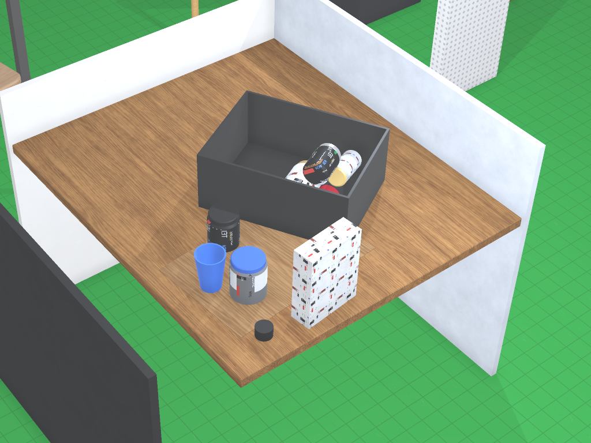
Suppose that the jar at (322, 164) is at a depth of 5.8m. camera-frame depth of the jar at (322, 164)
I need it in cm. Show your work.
Depth ≈ 580.0 cm (given)
There's nothing to calculate: the depth is 580.0 cm.
